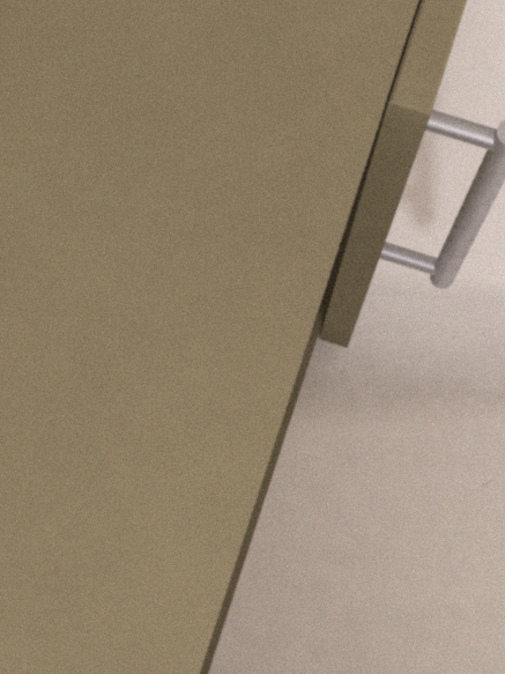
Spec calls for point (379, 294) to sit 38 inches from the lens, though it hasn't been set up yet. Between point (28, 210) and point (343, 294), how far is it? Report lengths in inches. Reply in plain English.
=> About 9 inches apart.
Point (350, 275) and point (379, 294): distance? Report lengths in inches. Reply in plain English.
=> Around 4 inches.
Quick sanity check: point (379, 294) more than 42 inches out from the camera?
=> No
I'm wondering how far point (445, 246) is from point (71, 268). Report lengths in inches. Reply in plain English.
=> roughly 9 inches
